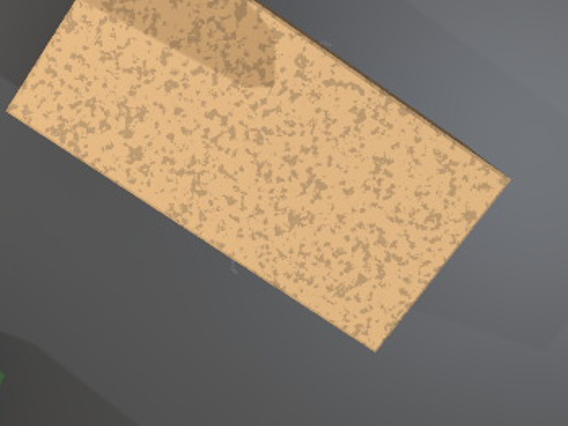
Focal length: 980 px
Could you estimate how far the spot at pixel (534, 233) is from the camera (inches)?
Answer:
I'd estimate 11.6 inches.
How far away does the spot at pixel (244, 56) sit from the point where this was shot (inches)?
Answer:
The depth is 8.9 inches.
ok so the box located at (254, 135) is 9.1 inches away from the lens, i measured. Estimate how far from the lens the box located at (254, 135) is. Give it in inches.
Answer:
It's 9.1 inches away.
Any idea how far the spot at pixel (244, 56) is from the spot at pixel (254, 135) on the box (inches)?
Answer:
It comes to 0.7 inches.
